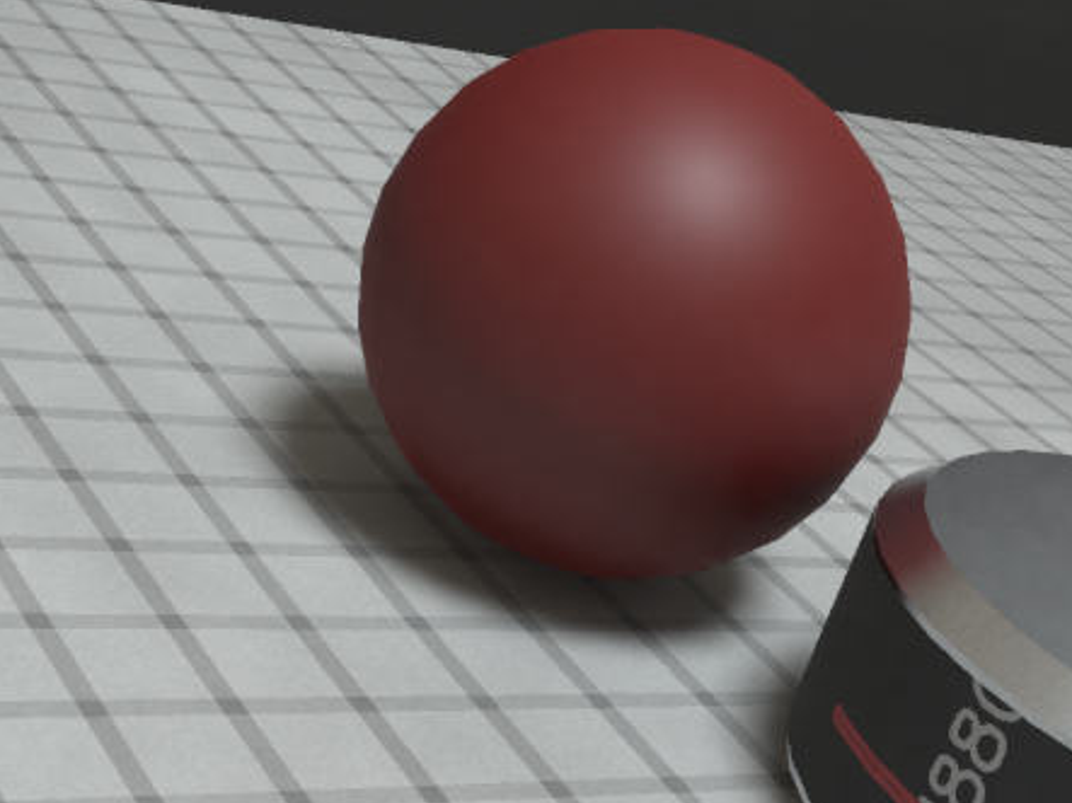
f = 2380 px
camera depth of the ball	257 mm
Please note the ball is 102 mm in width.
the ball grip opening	102 mm
